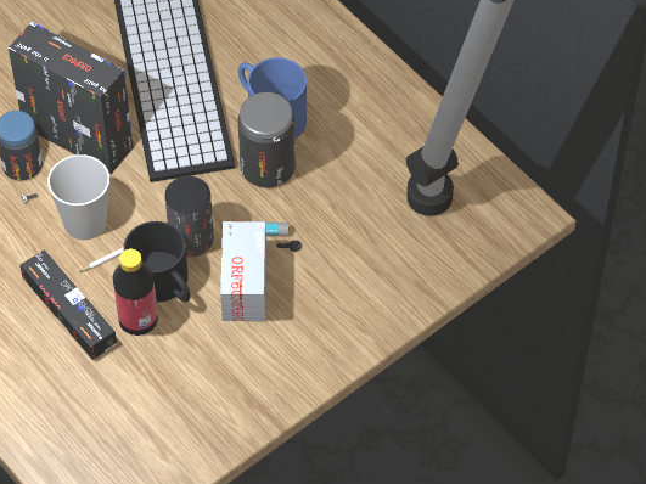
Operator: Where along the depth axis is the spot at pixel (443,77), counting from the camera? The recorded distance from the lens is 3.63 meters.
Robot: 3.63 meters
